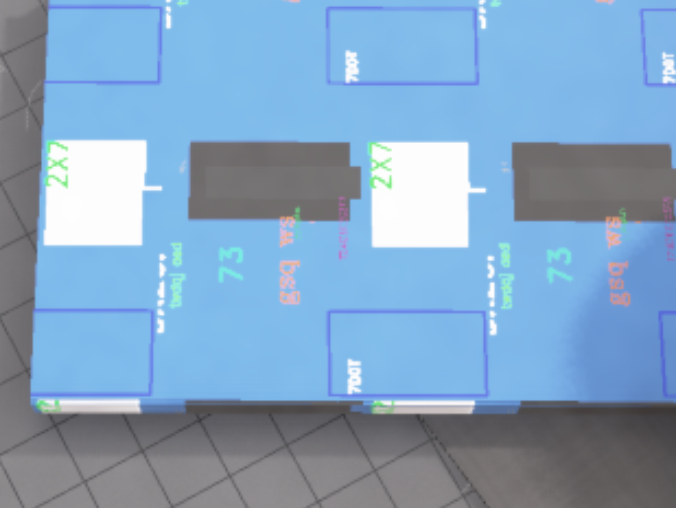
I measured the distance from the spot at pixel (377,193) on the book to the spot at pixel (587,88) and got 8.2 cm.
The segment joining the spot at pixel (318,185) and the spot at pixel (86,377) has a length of 10.1 cm.
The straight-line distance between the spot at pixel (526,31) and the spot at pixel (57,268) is 18 cm.
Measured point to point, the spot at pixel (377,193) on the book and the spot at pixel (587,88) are 8.2 cm apart.
